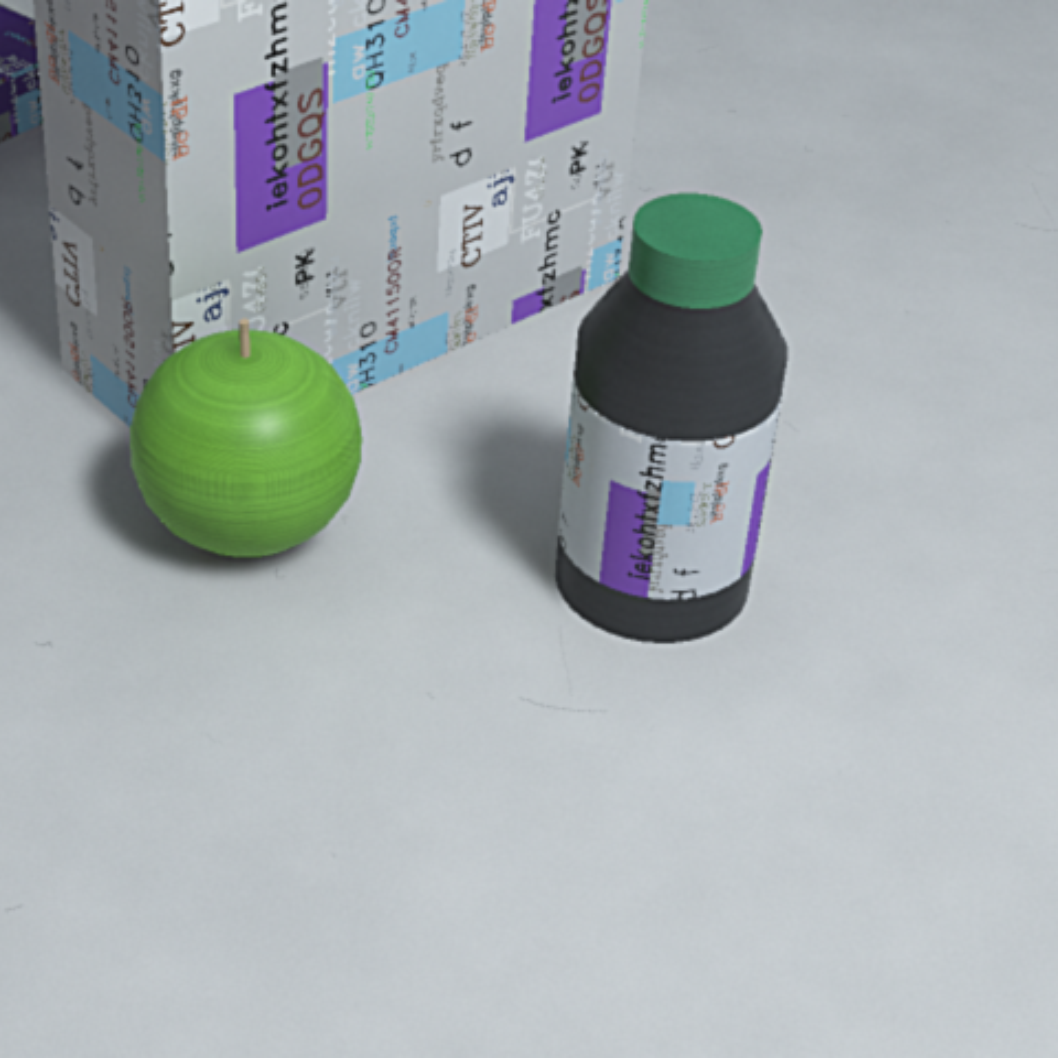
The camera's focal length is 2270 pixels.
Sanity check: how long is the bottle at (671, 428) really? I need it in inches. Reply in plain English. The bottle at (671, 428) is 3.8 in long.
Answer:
The span of the bottle at (671, 428) along its longest direction is 3.8 in.
